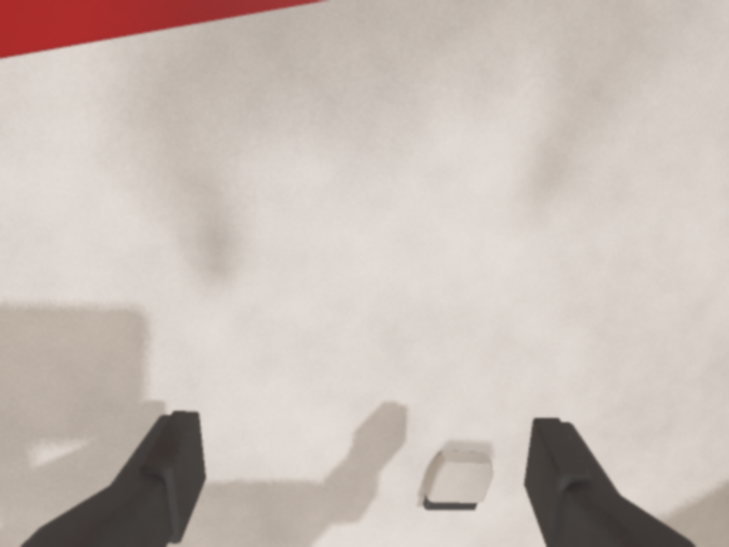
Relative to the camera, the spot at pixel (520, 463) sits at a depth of 246 mm.
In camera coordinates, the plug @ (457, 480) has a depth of 229 mm.
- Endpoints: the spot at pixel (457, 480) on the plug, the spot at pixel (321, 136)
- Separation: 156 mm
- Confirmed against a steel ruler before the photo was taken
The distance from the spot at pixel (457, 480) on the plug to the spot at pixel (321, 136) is 156 mm.
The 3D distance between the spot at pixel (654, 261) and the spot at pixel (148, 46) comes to 205 mm.
